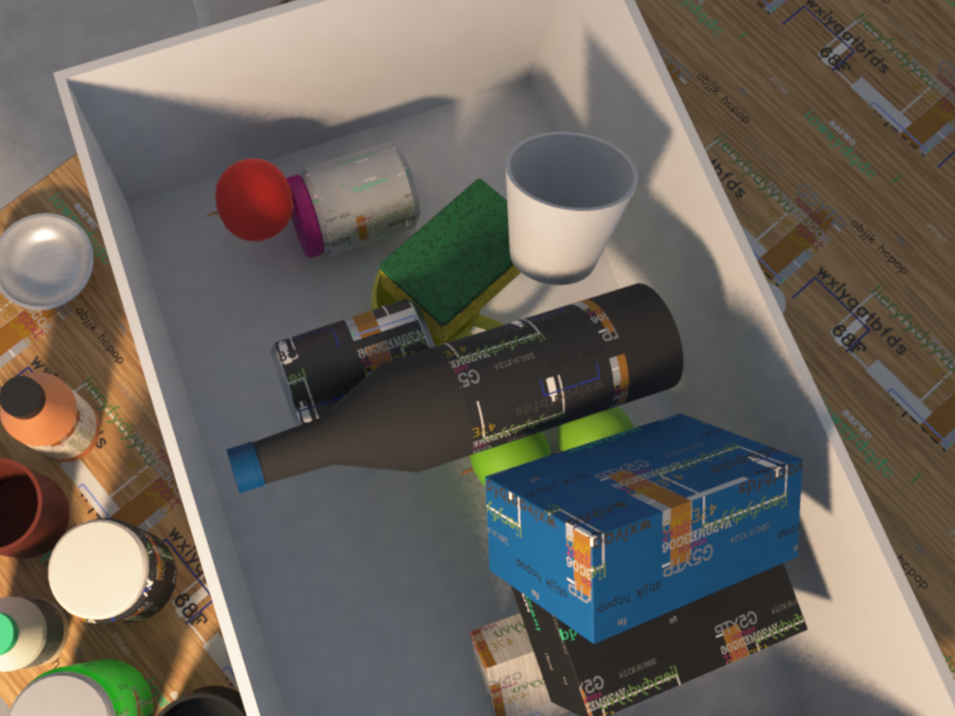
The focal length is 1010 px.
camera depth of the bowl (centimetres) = 88.7
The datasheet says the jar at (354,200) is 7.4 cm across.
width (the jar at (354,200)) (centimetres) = 7.4
